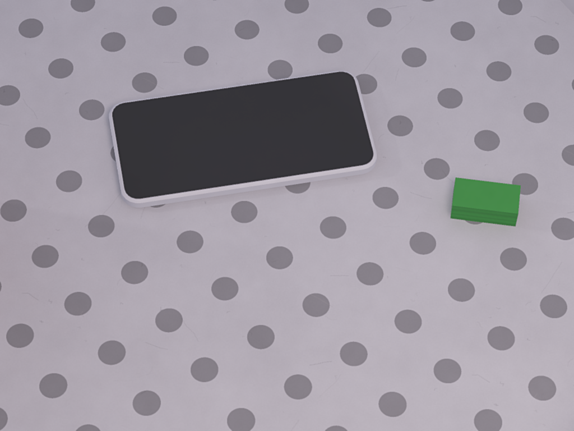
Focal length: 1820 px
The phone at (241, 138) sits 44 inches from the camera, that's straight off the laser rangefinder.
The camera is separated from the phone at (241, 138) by 44 inches.
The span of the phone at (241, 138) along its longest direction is 6.2 inches.
